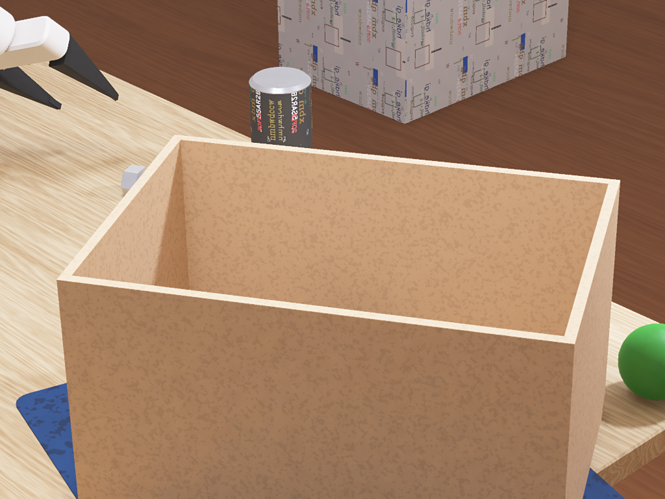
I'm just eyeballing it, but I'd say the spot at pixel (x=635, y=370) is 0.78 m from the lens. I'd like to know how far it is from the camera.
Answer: 1.52 m
